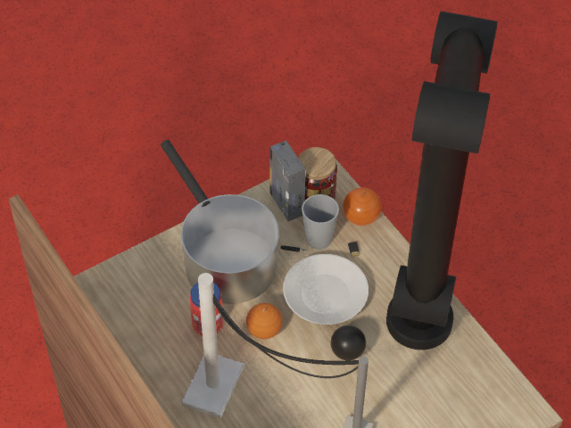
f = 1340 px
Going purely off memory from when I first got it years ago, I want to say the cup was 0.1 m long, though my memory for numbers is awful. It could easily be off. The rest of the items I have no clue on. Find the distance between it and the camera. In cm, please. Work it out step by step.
True size ≈ 11.4 cm
Edge pixels: (311, 247), (323, 195)
Apparent size = √((323 - 311)² + (247 - 195)²) = 53 px
Distance = focal length · true size / apparent size = 1340 · 11.4 / 53 = 288.2 cm
